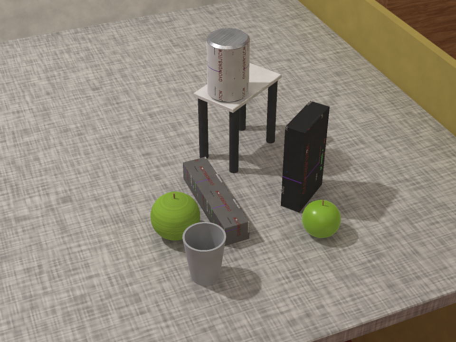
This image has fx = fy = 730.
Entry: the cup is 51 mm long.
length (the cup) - 51 mm
